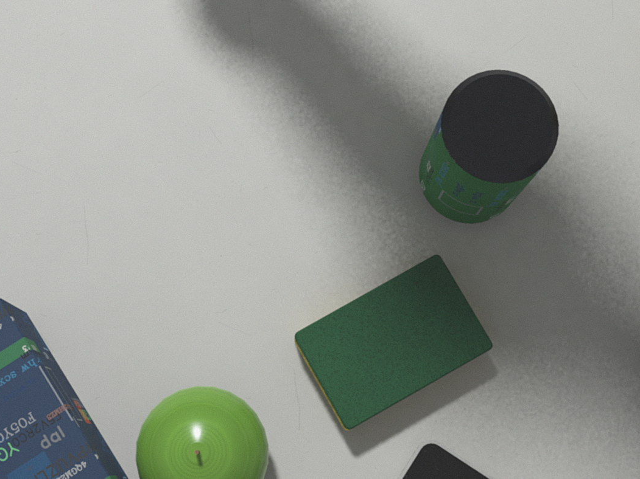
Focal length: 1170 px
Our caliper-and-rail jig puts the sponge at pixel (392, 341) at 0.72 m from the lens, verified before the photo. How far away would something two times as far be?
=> That would be 1.44 m.
